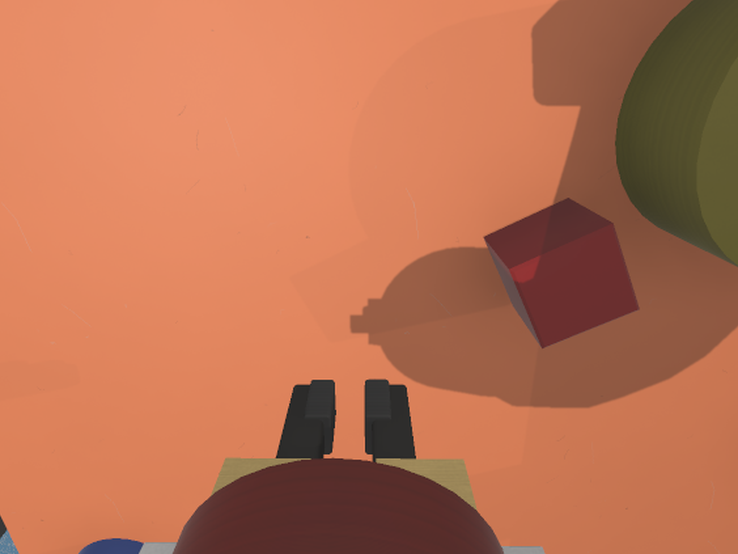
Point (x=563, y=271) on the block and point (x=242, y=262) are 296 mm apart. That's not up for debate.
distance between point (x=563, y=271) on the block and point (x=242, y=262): 296 mm
